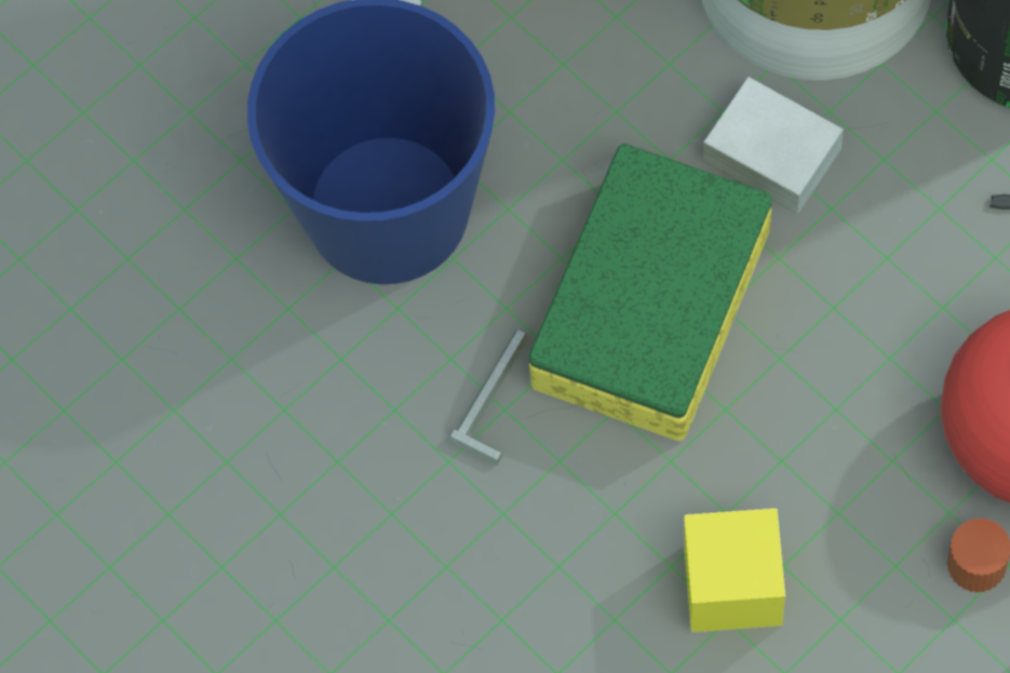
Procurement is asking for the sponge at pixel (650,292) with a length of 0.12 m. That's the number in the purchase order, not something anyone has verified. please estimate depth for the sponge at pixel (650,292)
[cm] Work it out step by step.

True size: about 9.4 cm
Endpoints: (600, 412), (699, 168)
Size in the image = sqrt((699 - 600)^2 + (412 - 168)^2) = 263 px
Focal length: about 3770 px
Distance from the camera = focal length * true size / size in the image = 3770 * 9.4 / 263 = 134.7 cm
